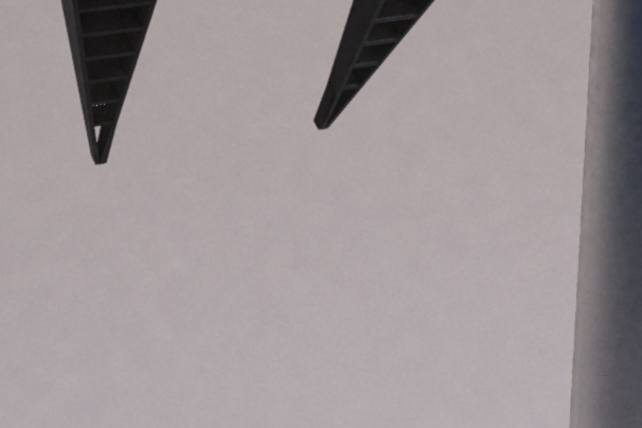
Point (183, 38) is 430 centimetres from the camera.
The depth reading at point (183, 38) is 430 centimetres.
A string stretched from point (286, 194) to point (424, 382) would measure 70.8 centimetres.
